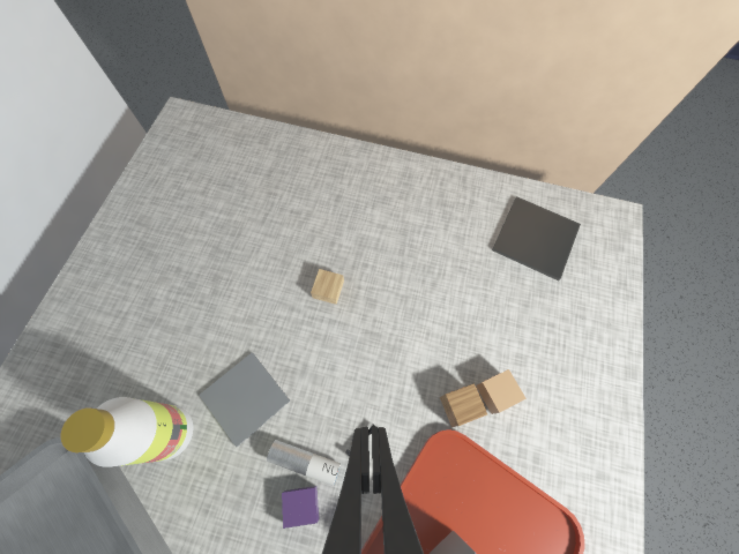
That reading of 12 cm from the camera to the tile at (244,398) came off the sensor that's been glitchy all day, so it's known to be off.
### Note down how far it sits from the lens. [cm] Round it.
Approx. 41 cm

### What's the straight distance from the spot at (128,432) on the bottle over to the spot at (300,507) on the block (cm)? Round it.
Approx. 17 cm

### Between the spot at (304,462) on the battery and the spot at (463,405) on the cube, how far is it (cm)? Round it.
Approx. 16 cm

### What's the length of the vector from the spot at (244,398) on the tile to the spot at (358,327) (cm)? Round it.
Approx. 14 cm

